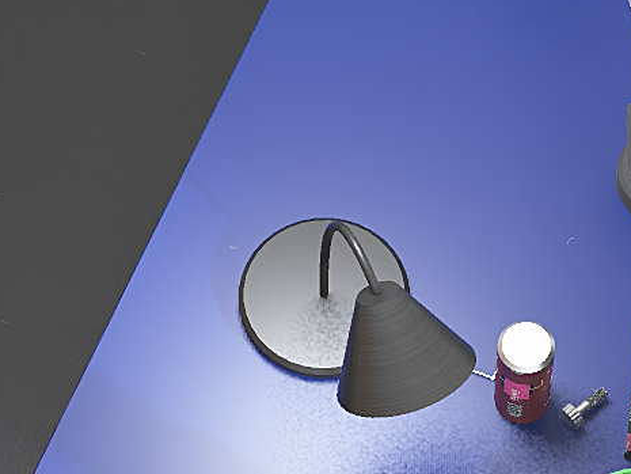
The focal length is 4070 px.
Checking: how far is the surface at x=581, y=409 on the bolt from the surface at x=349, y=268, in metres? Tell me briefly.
Approximately 0.3 m.
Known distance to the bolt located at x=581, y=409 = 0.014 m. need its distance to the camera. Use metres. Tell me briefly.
0.014 m can't be right. It looks like about 3.8 m.
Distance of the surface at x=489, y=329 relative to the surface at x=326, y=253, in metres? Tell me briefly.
I'd say 0.2 m.
